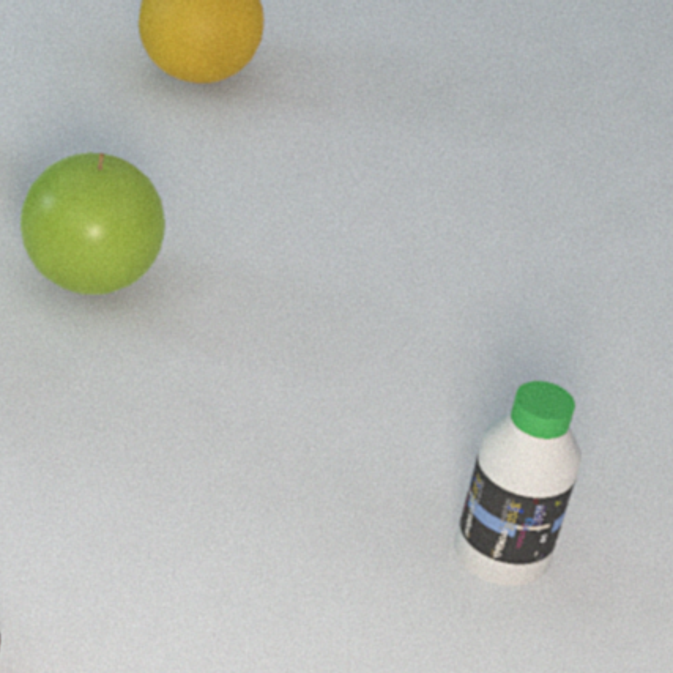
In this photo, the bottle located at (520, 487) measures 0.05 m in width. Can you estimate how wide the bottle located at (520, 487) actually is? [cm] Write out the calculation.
Real size = 5.0 cm (your figure)
No estimate is needed, so the answer is 5.0 cm.
